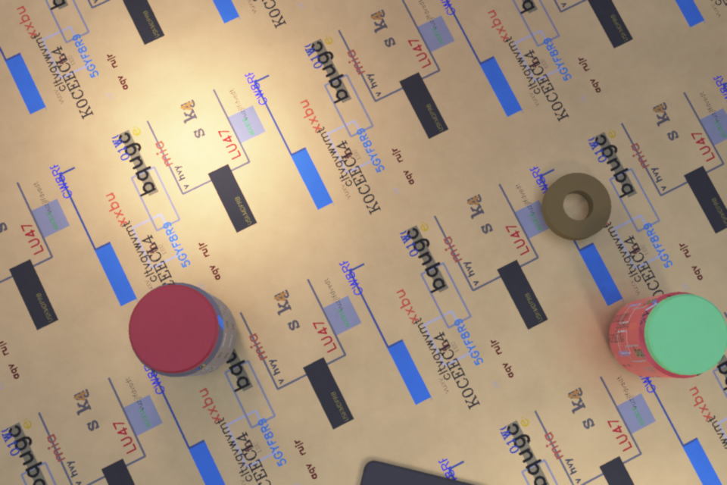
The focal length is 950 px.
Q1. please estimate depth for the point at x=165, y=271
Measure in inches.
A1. About 39.5 in

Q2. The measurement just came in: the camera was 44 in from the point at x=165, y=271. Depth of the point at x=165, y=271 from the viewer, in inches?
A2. 44 in

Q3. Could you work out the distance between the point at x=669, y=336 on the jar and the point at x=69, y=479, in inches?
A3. About 26.8 in

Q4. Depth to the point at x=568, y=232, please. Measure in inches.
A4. About 43.9 in

